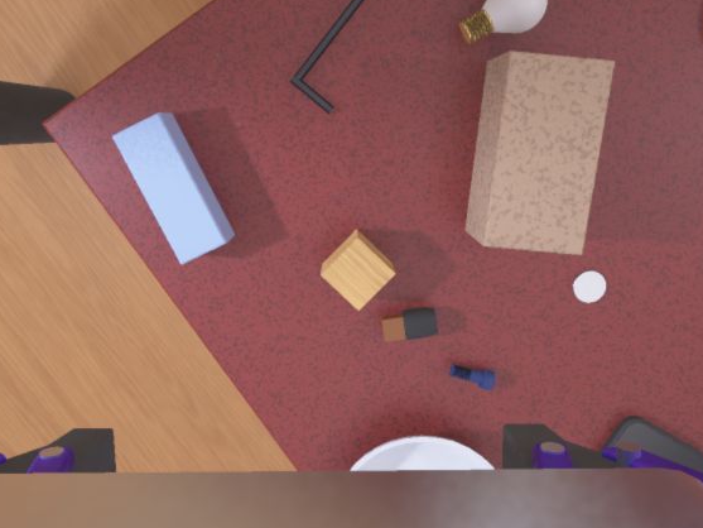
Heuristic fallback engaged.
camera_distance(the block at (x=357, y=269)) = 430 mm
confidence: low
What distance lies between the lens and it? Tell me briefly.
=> Approximately 362 mm.
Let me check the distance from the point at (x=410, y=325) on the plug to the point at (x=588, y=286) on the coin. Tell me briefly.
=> Roughly 114 mm in a straight line.
